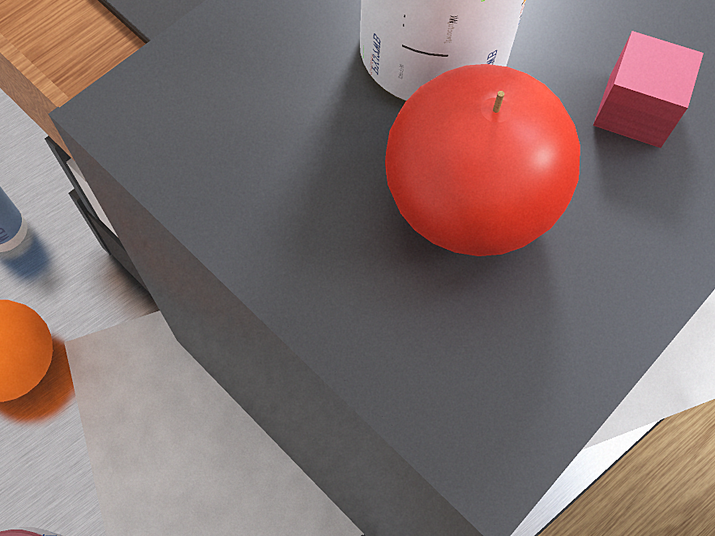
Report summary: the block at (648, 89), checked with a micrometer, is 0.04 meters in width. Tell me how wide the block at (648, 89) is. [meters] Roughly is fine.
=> 0.04 meters wide.
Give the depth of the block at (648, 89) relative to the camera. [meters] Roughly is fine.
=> 0.4 meters.
